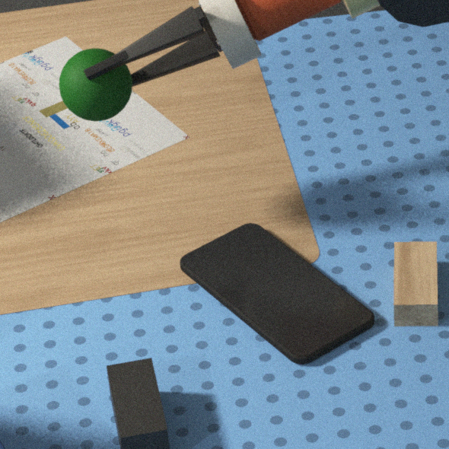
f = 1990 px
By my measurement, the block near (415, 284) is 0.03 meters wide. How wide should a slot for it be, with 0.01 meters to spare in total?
That comes to 0.04 meters.
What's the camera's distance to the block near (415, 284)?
1.4 meters from the camera.
